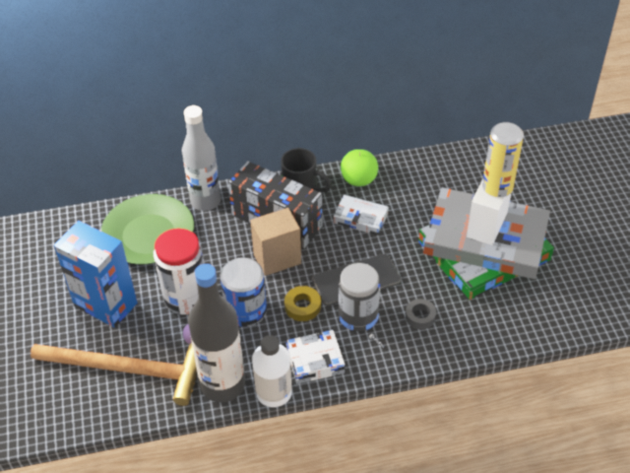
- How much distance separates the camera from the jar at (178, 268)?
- About 1.7m.
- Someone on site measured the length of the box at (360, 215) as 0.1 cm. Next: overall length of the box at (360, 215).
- 0.1 cm can't be right. It looks like about 0.1m.
